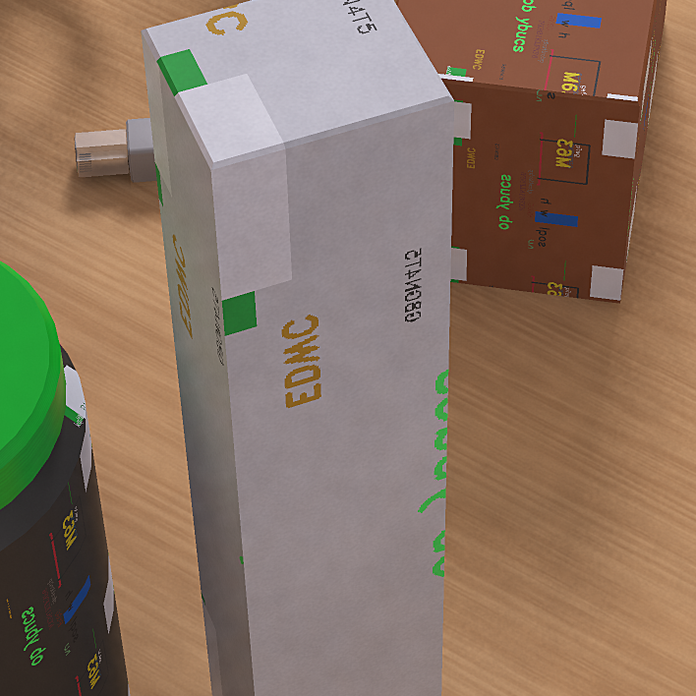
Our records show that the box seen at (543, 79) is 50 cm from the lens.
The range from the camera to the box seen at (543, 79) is 50 cm.
